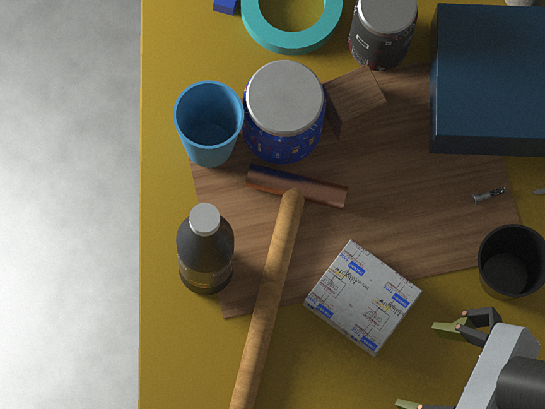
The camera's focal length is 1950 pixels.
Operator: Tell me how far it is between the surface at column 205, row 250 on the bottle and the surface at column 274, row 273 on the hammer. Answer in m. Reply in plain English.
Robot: 0.16 m
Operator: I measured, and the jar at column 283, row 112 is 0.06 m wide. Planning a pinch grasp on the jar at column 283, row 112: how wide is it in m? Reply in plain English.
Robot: 0.06 m, as you mentioned.
